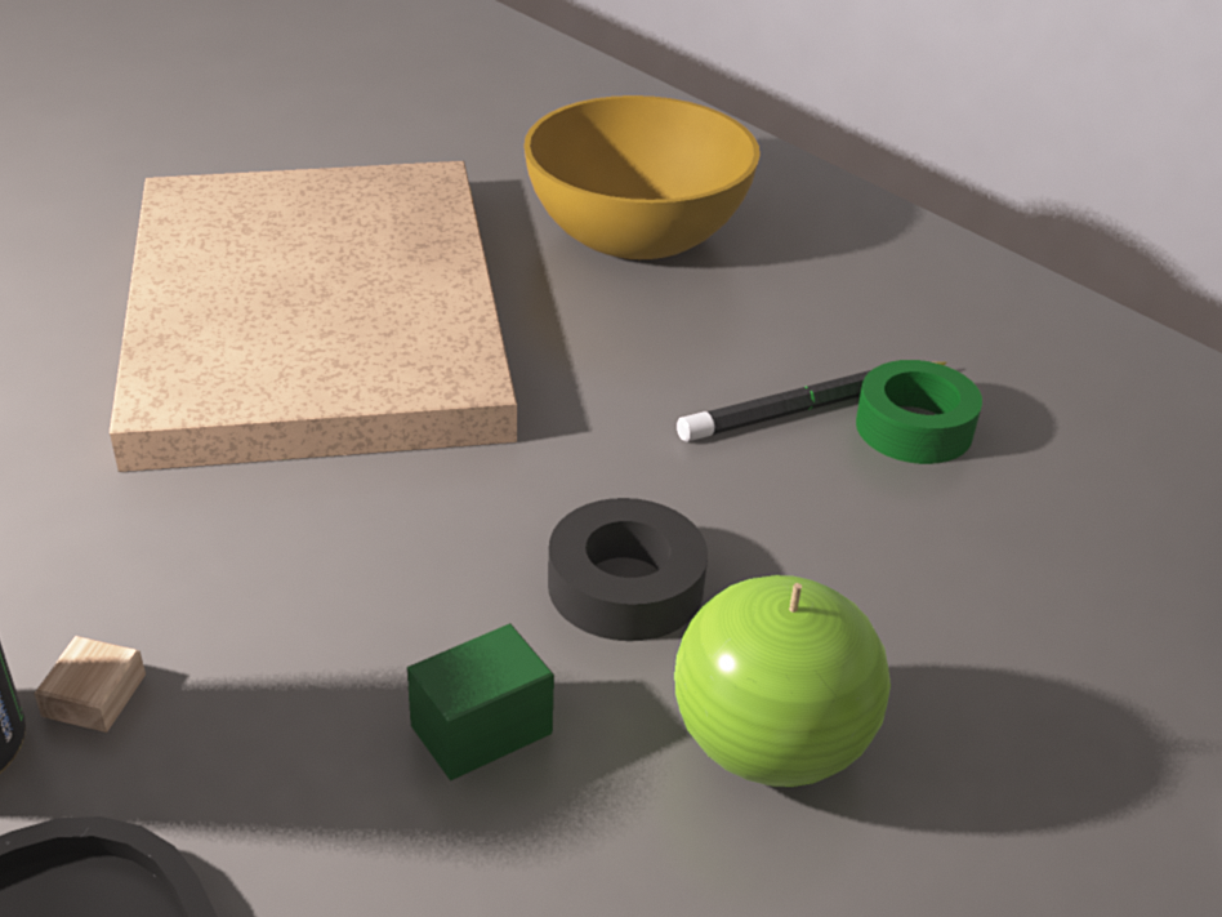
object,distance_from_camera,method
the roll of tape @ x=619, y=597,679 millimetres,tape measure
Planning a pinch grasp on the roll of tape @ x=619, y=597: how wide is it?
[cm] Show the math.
Distance from the camera = 67.9 cm (given)
Edge pixels: (548, 569), (705, 569)
Size in pixels = 705 − 548 = 157 px
Focal length ≈ 1450 px
Physical size = distance from the camera × size in pixels / focal length = 67.9 × 157 / 1450 = 7.4 cm
